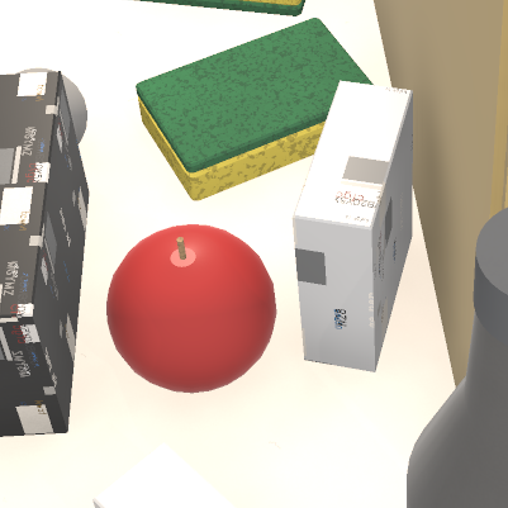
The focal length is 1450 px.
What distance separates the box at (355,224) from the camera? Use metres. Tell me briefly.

The distance from the camera to the box at (355,224) is 0.516 m.

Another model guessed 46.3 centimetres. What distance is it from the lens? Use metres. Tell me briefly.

The depth of the box at (355,224) is 0.516 m.

